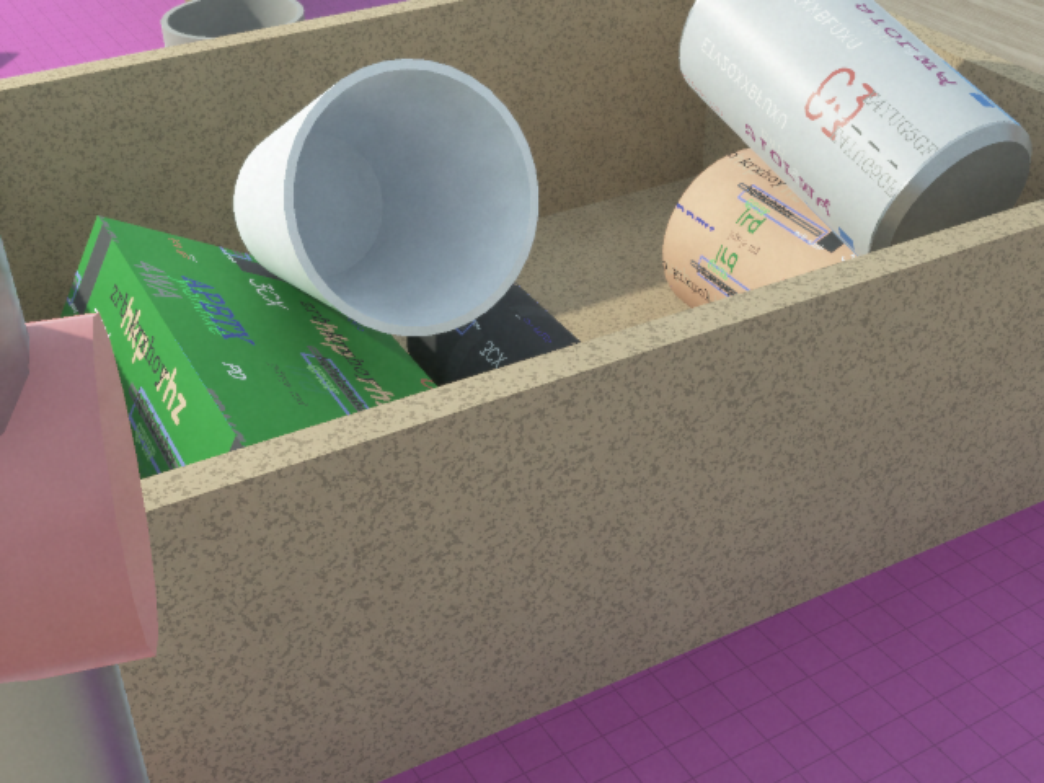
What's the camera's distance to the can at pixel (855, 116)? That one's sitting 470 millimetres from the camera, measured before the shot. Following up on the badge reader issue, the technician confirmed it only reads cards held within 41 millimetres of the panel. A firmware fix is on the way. 470 millimetres
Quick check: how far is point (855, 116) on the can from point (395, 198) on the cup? 174 millimetres
